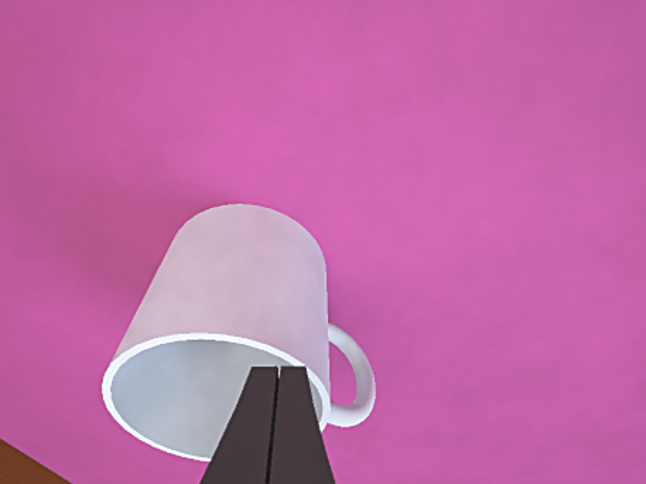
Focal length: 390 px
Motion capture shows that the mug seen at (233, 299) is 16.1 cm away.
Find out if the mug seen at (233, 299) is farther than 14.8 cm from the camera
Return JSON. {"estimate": true}
